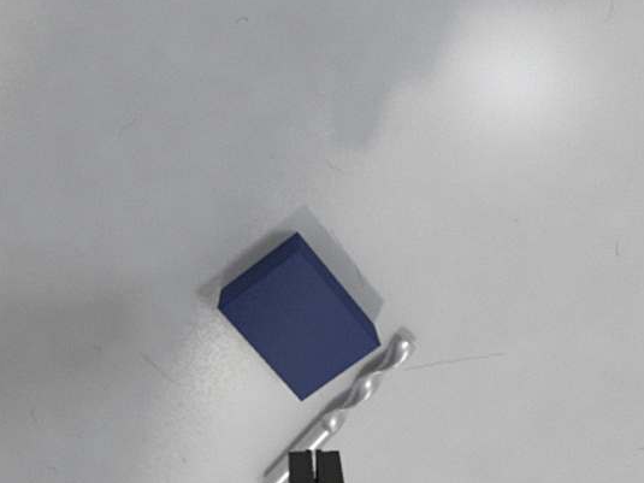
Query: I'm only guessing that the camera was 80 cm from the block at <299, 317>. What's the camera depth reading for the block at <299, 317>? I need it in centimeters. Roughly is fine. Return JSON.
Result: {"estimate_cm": 26}
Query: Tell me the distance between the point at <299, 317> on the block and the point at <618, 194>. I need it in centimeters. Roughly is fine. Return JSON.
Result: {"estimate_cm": 14}
